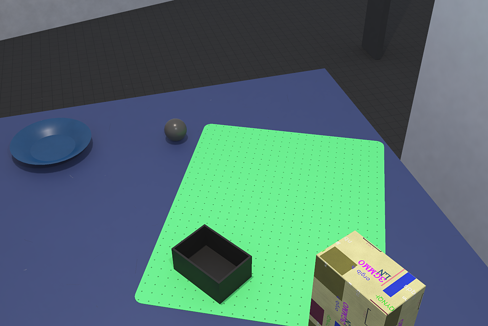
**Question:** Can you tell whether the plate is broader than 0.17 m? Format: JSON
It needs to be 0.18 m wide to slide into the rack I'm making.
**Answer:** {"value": false}

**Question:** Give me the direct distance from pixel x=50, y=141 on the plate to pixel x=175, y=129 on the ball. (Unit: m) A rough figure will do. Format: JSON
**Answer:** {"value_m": 0.24}

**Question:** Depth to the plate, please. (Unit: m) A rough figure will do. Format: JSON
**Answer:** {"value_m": 1.08}

